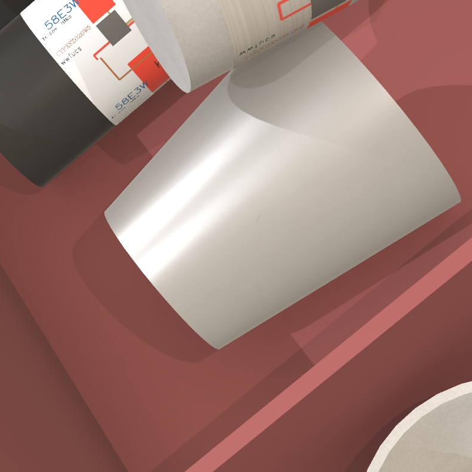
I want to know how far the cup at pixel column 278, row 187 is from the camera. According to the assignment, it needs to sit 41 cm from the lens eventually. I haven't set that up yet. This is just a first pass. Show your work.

True size ≈ 9.7 cm
Opposite edges: (136, 263), (397, 104)
Size in the image = √((397 - 136)² + (263 - 104)²) = 306 px
Focal length ≈ 1200 px
Depth = focal length × true size / size in the image = 1200 × 9.7 / 306 = 38.0 cm
